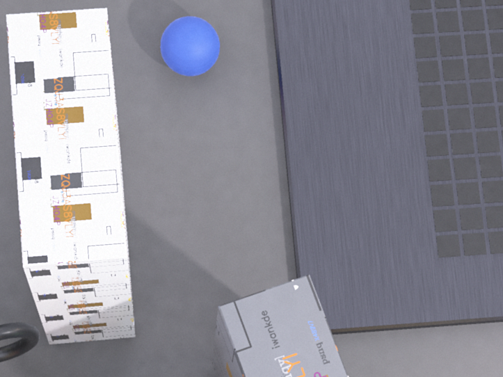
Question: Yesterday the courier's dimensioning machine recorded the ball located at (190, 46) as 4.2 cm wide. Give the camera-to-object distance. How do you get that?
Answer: True size = 4.2 cm (as stated)
Endpoints: (161, 46), (219, 46)
Size in pixels = 219 - 161 = 58 px
Focal length ≈ 1750 px
Depth = focal length · true size / size in pixels = 1750 · 4.2 / 58 = 126.7 cm
